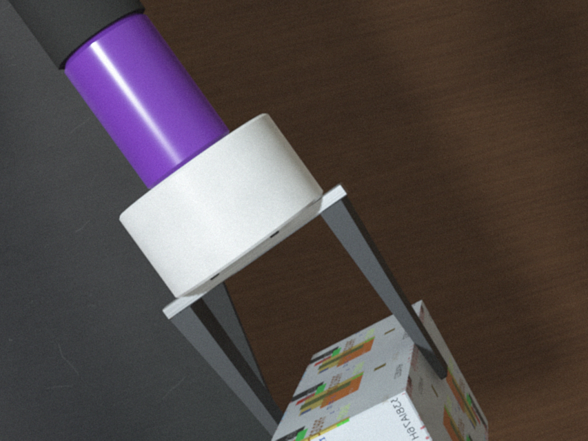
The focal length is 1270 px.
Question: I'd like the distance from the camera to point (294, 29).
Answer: Depth: 1965 mm.

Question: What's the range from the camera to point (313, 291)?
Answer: That's 1652 mm.

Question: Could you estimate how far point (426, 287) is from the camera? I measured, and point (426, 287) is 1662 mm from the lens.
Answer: No need to estimate: it's 1662 mm.

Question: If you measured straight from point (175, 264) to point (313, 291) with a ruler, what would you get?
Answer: Straight line: 1094 mm.

